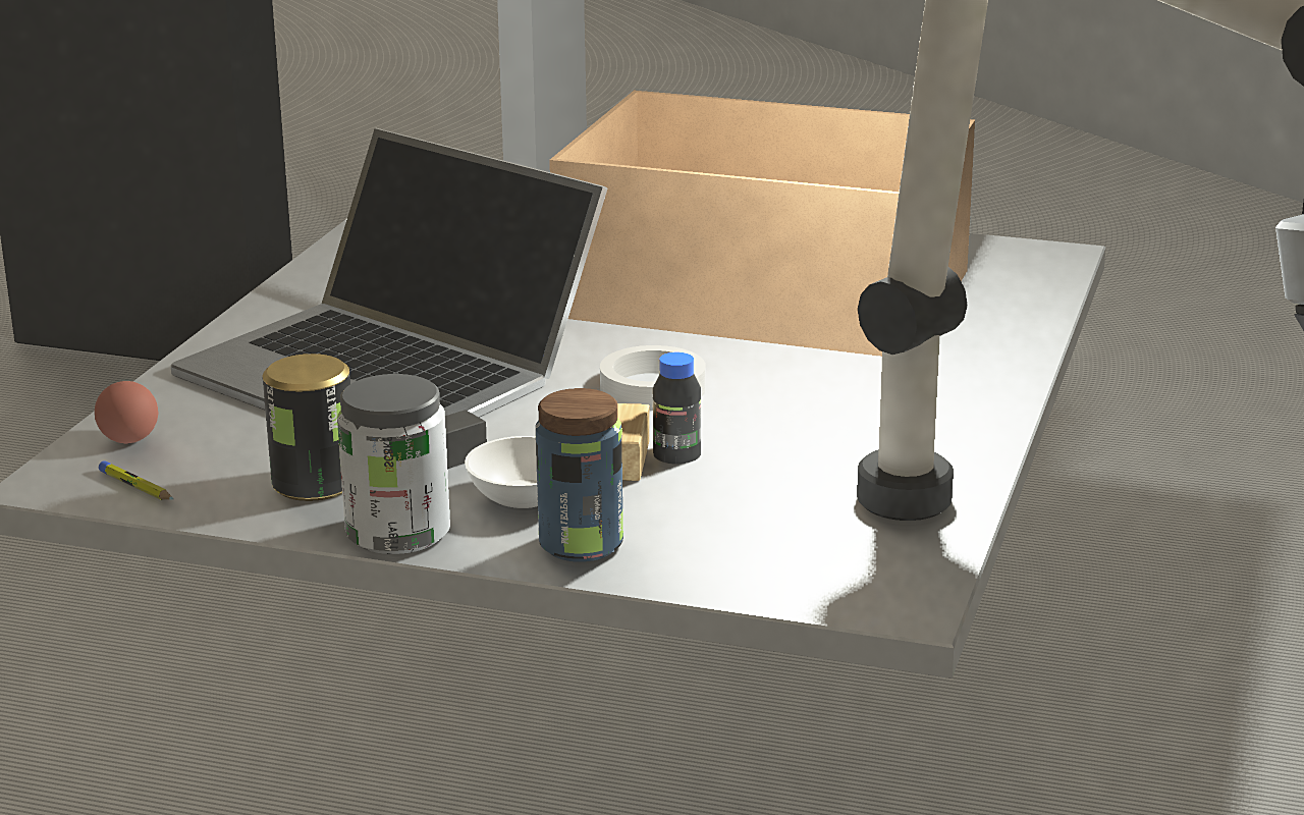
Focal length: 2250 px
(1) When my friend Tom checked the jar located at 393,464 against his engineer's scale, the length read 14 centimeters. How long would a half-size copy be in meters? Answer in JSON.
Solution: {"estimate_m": 0.07}
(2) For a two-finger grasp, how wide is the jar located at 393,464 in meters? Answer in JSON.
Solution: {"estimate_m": 0.08}
